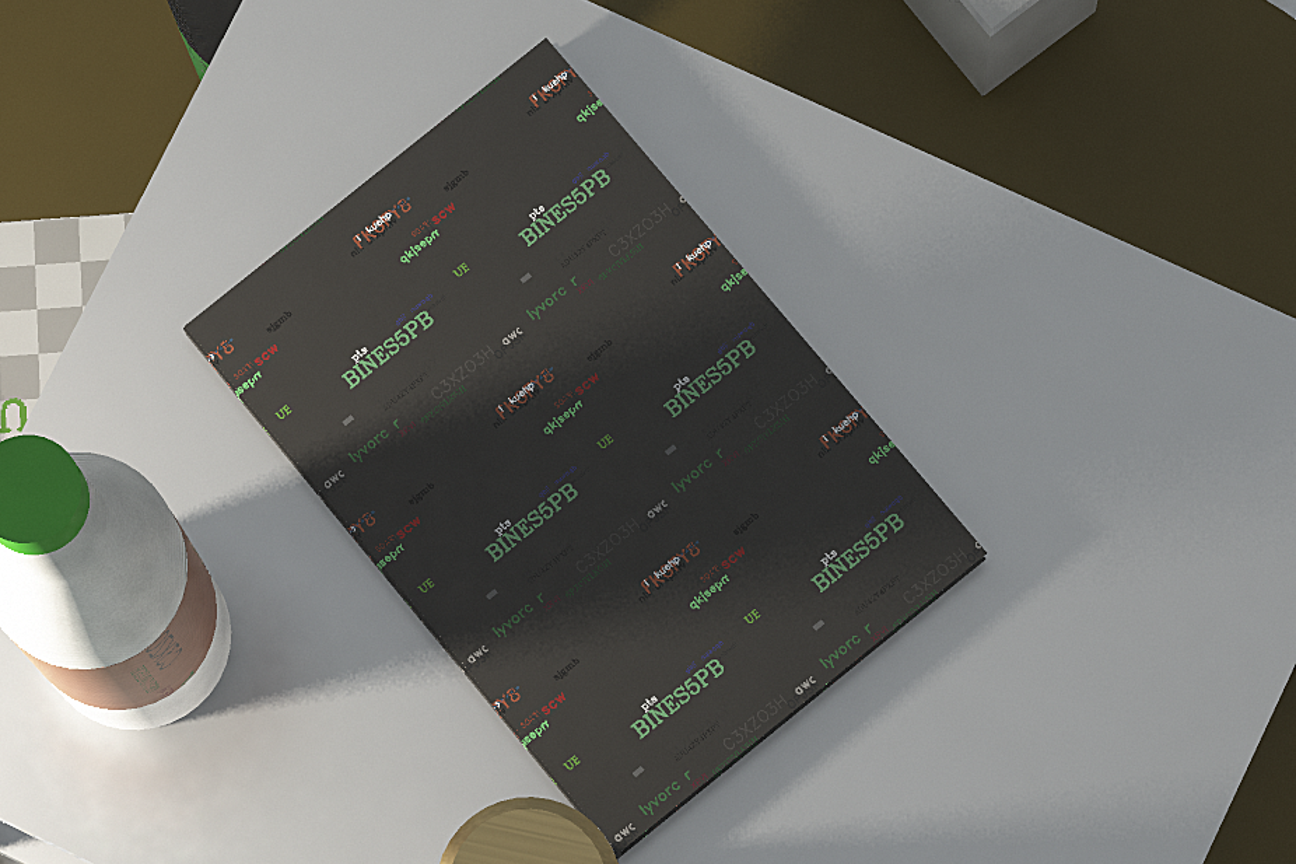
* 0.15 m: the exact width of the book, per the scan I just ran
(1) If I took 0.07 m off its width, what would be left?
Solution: It works out to 0.08 m.
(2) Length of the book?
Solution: 0.22 m end to end.
